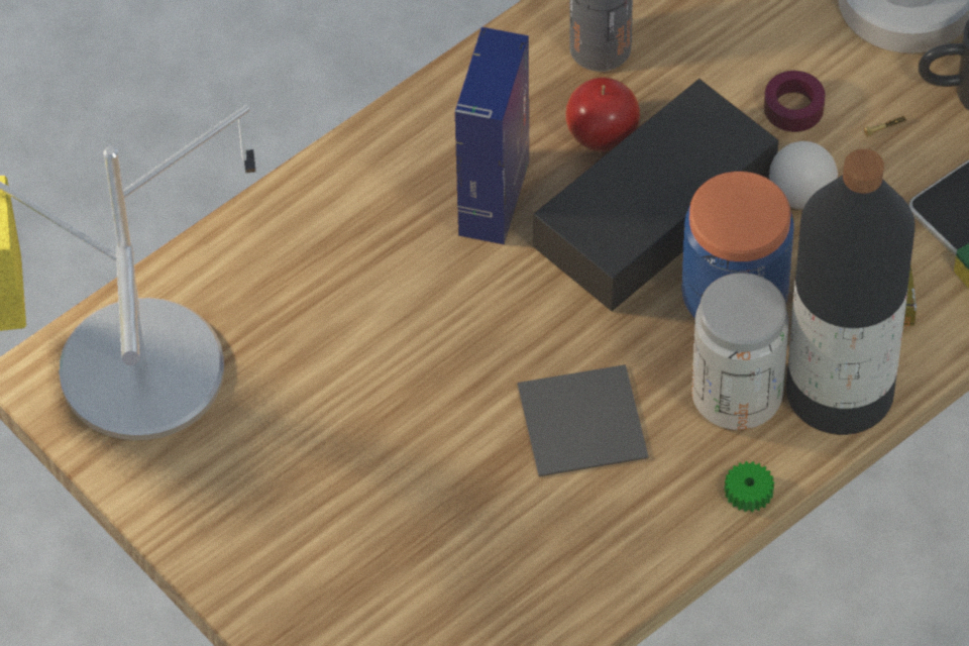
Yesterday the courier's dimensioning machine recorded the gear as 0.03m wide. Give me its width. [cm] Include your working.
Actual span ≈ 3.0 cm (your figure)
No estimate is needed, so the answer is 3.0 cm.
